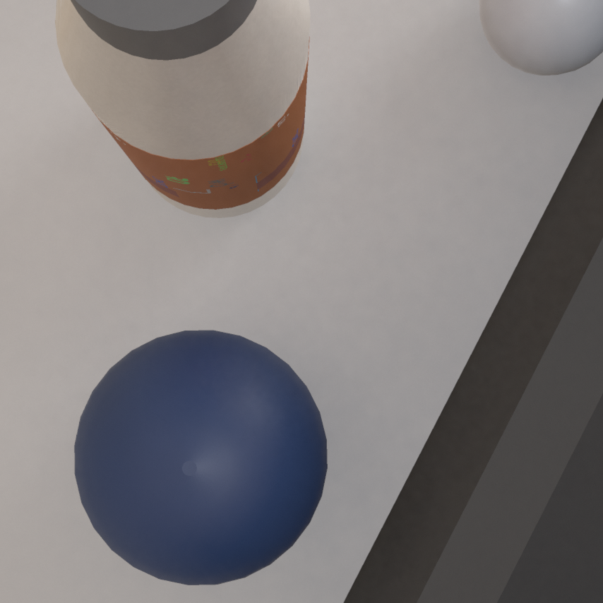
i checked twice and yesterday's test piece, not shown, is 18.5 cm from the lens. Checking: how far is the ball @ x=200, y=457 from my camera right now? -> approx. 19.9 cm
